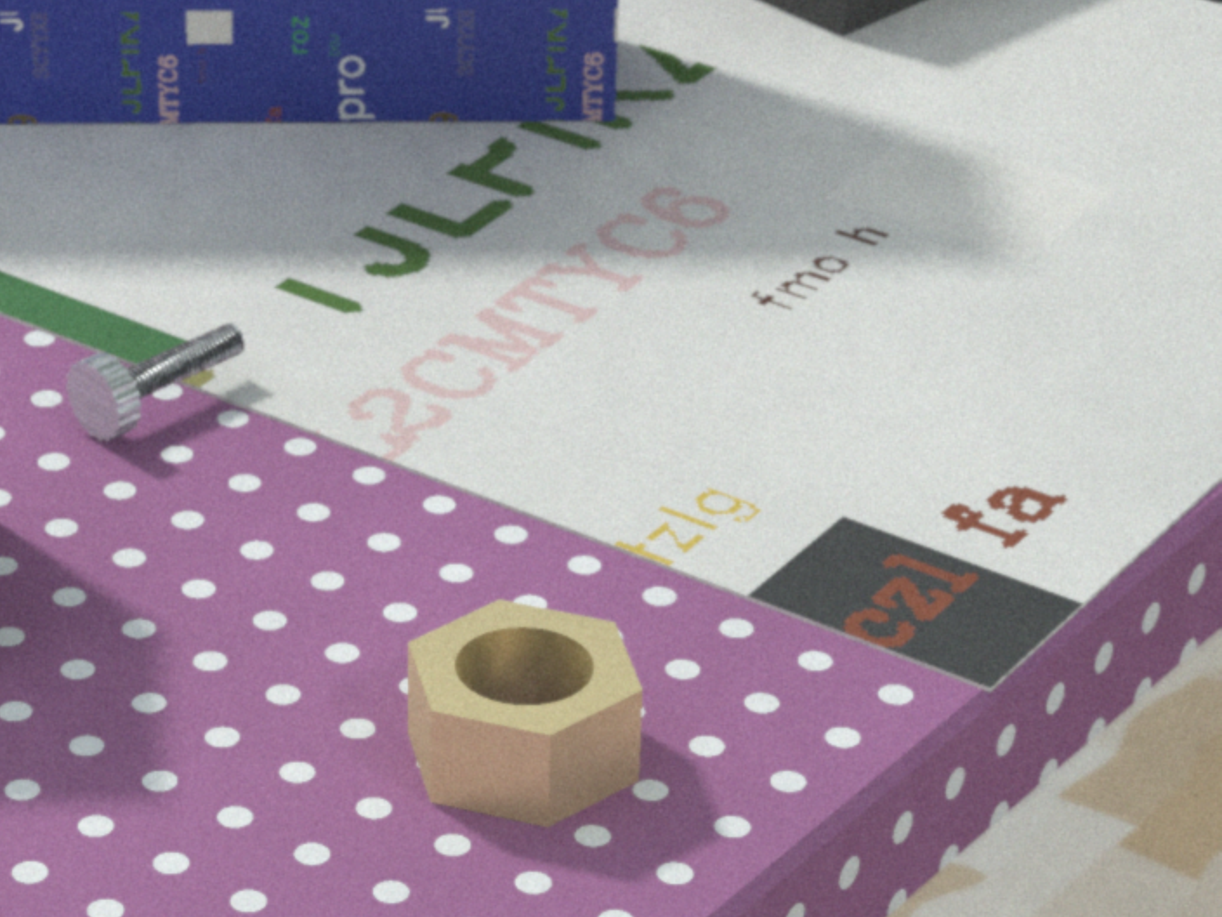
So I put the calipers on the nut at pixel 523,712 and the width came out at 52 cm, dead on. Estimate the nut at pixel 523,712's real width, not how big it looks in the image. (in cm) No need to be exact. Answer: That 52 cm doesn't fit this picture. I'd estimate 3 cm.
